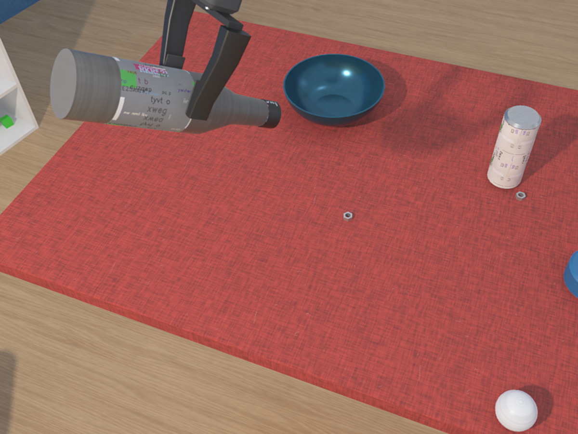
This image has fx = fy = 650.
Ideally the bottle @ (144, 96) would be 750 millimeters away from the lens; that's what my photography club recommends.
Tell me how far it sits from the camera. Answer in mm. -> 574 mm
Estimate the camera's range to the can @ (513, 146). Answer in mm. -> 966 mm
